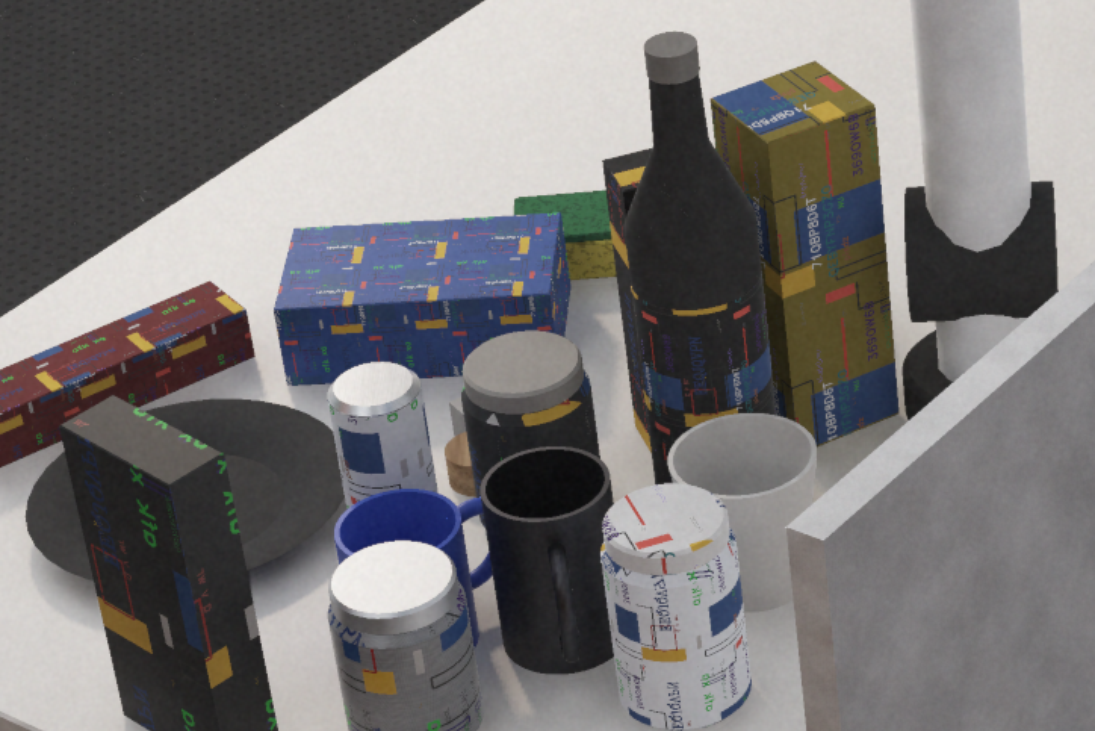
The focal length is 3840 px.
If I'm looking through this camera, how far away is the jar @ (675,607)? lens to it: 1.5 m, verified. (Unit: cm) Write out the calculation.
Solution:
Depth ~ 150.0 cm (given)
So the depth is 150.0 cm.
